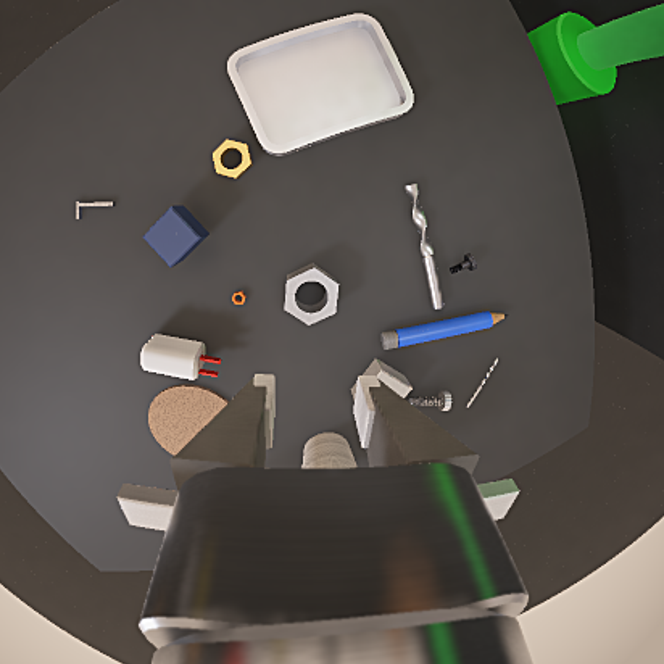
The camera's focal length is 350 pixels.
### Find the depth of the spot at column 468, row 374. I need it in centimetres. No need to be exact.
~32 centimeters

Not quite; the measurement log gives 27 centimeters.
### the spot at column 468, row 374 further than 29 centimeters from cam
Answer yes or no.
no

